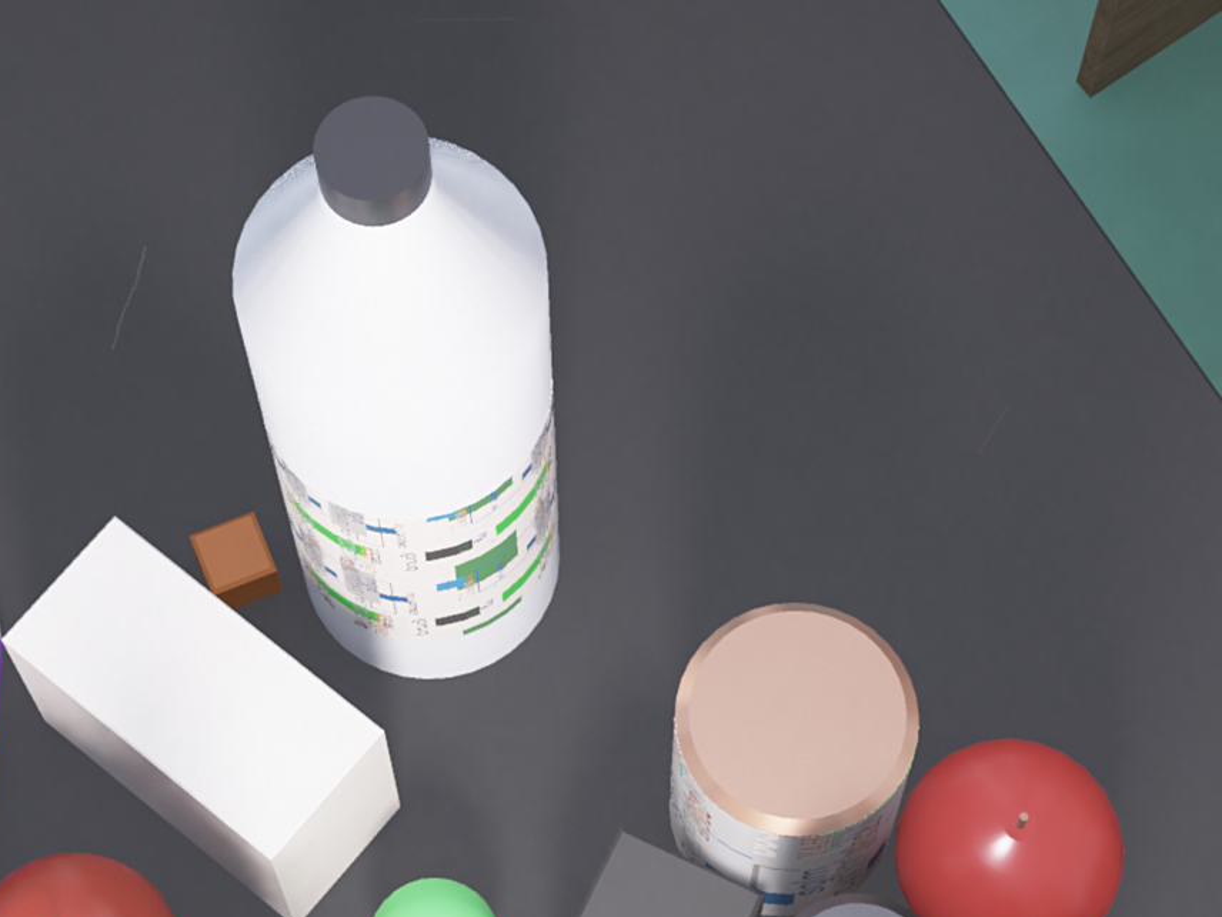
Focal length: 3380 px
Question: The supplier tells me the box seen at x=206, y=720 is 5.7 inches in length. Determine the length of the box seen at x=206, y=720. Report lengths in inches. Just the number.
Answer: 5.7

